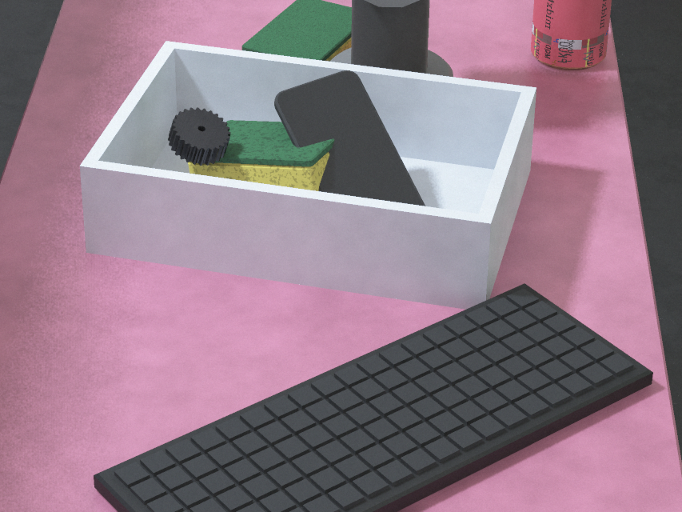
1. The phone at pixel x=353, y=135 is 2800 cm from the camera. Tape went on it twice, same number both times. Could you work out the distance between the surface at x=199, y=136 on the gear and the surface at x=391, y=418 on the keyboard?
Around 30 cm.
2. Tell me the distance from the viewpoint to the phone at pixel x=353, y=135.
That 2800 cm doesn't fit this picture. I'd estimate 147 cm.
